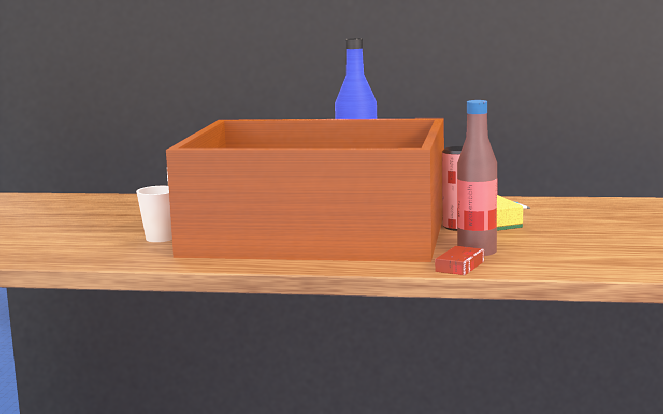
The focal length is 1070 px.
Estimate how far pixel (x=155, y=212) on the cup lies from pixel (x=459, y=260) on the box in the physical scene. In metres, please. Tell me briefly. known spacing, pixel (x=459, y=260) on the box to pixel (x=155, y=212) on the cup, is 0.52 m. 0.52 m, going by the figure you gave.
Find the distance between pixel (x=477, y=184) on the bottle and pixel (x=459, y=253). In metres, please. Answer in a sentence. I get 0.11 m.
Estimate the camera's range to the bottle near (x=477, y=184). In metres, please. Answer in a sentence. It's 1.59 m away.
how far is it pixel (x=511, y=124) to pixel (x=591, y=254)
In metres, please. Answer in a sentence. I get 0.66 m.
